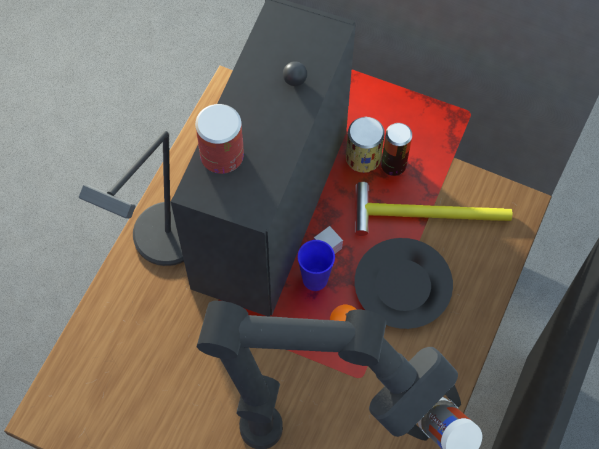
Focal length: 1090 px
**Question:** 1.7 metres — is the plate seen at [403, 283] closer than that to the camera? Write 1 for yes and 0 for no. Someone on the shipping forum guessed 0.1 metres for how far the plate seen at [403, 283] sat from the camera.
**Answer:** 0.

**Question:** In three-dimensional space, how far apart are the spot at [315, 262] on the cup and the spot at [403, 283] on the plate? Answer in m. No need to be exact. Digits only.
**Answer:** 0.2

